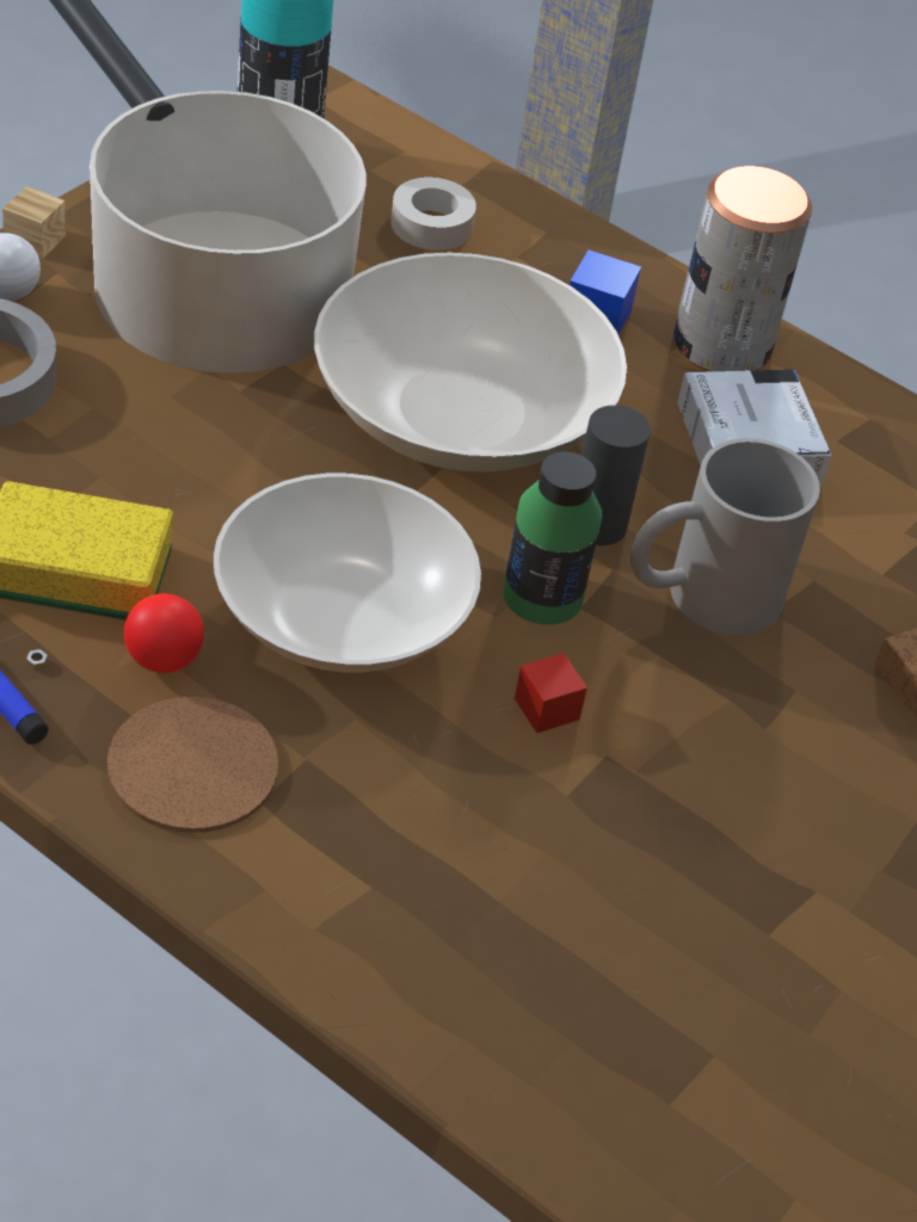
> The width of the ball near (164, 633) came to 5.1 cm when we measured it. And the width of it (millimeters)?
51 millimeters
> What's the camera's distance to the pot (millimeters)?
about 1801 millimeters
